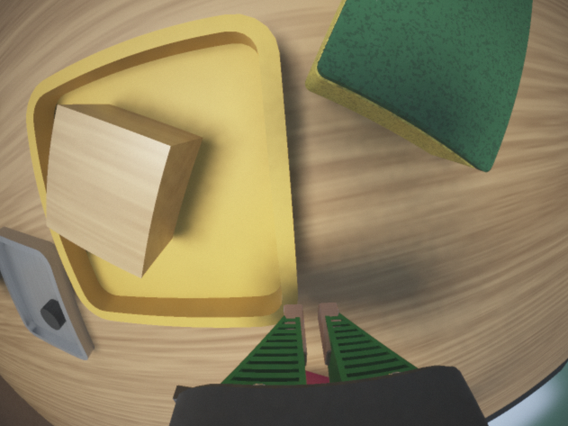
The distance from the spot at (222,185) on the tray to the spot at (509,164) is 158 mm.
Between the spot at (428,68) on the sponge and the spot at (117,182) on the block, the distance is 101 mm.
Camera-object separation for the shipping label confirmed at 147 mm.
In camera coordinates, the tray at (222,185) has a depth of 106 mm.
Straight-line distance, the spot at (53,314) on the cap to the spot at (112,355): 60 mm.
